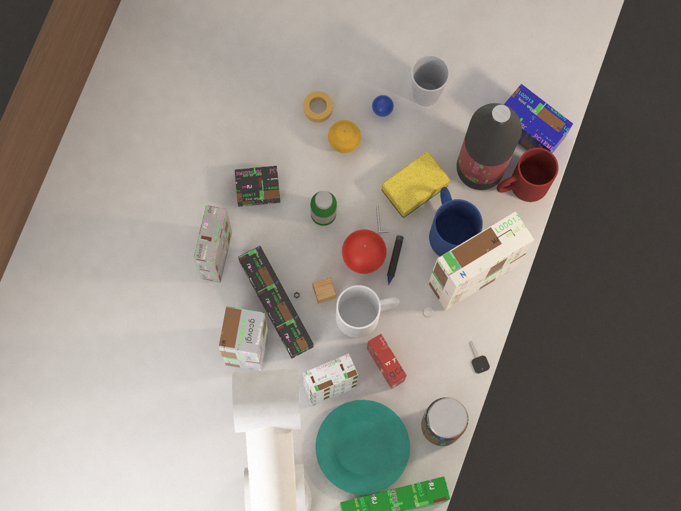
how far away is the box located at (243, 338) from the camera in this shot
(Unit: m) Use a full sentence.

The box located at (243, 338) has a depth from the camera of 2.44 metres.

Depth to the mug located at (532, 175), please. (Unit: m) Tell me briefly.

The depth at the mug located at (532, 175) is 2.71 metres.

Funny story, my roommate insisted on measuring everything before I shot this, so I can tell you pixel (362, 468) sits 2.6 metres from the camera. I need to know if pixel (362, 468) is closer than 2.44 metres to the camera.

no

